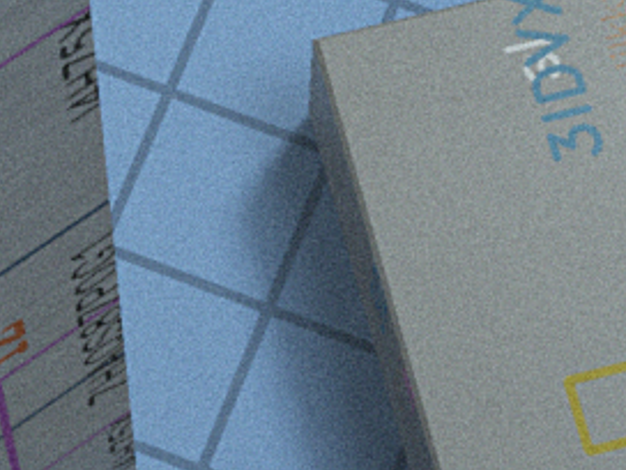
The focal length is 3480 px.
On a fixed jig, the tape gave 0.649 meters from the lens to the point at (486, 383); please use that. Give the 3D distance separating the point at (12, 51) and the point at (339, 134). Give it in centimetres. 21.6 centimetres
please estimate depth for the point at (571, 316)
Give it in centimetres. The depth is 65.4 centimetres.
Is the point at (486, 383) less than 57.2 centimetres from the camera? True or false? False
